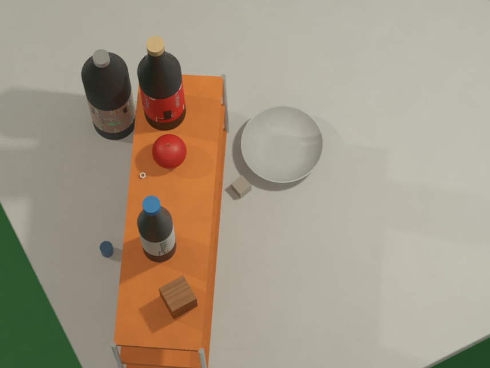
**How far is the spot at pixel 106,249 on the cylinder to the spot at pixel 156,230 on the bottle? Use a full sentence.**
The 3D distance between the spot at pixel 106,249 on the cylinder and the spot at pixel 156,230 on the bottle comes to 0.43 metres.

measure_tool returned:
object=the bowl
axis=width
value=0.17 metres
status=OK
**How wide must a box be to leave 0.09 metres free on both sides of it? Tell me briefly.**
That would be 0.35 metres.

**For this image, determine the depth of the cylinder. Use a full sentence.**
In camera coordinates, the cylinder has a depth of 3.69 metres.

